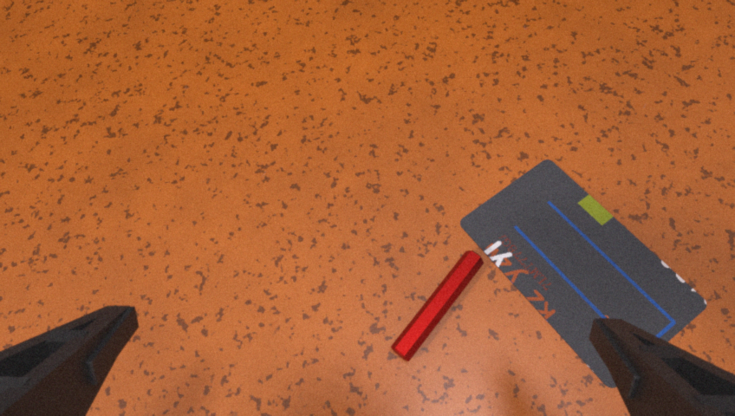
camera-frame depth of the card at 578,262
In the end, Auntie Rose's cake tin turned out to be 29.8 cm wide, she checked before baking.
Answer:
19.8 cm.
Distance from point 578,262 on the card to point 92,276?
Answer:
20.9 cm.
